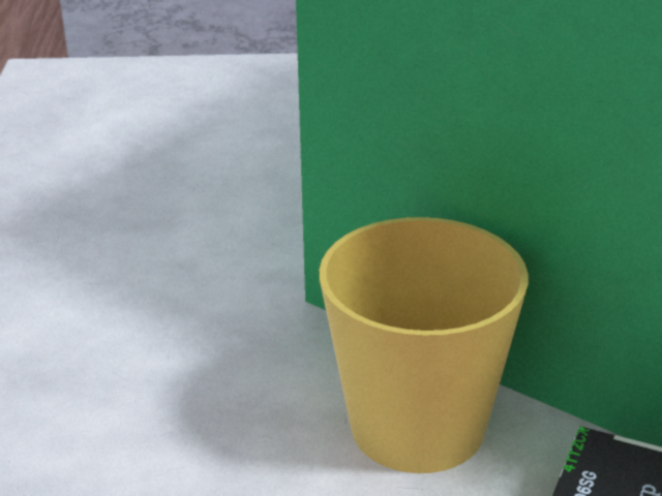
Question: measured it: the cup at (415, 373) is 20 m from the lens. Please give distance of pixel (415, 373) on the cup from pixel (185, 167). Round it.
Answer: About 13 inches apart.

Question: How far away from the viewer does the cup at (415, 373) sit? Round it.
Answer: Roughly 20 inches. The 20 m figure must have the wrong number or unit.

